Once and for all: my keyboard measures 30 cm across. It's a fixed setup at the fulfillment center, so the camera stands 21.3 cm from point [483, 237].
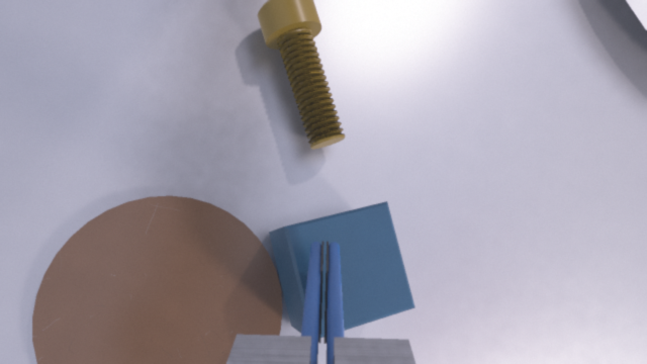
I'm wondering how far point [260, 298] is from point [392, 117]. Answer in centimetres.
about 9.6 cm
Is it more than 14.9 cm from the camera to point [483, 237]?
yes
